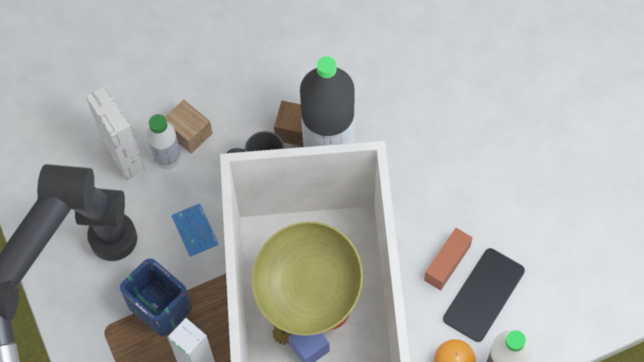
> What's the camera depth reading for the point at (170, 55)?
~2.34 m
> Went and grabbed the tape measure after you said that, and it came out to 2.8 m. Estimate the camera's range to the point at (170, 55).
2.8 m
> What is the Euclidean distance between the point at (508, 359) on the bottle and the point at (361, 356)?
~0.31 m
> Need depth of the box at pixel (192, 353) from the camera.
~2.29 m
